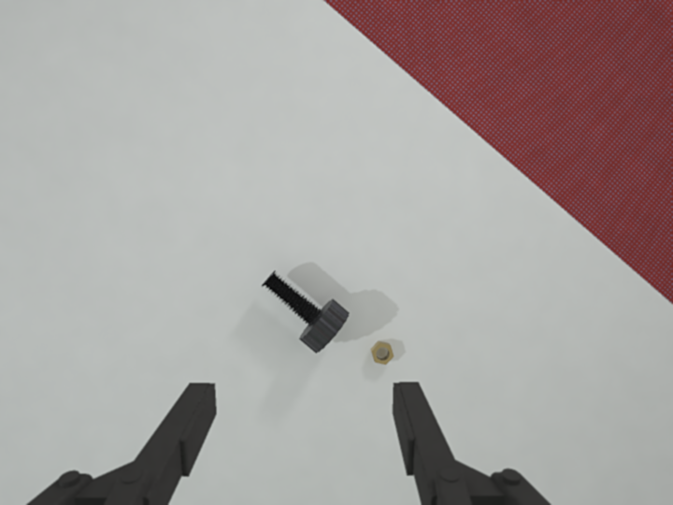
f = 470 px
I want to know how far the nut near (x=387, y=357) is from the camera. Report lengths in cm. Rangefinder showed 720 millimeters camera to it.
72 centimeters
